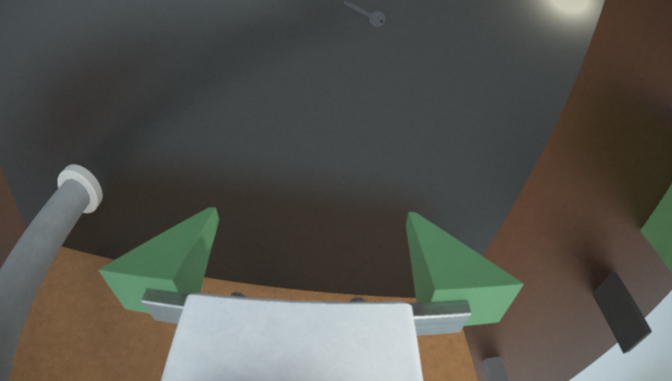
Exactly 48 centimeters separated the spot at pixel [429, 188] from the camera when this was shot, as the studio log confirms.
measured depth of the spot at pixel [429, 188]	48 centimeters.
